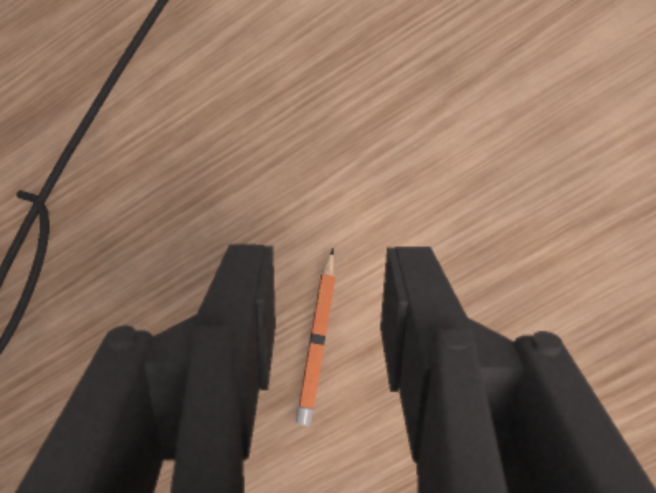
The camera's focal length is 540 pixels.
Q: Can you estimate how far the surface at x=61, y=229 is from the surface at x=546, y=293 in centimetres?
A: 33.5 centimetres
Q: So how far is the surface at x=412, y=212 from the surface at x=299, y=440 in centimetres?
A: 15.2 centimetres
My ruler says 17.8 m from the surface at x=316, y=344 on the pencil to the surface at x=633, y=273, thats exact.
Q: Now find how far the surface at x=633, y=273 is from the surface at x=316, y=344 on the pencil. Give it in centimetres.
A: Roughly 17.8 centimetres. The 17.8 m figure must have the wrong number or unit.
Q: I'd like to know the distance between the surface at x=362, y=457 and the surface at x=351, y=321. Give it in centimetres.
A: 7.7 centimetres
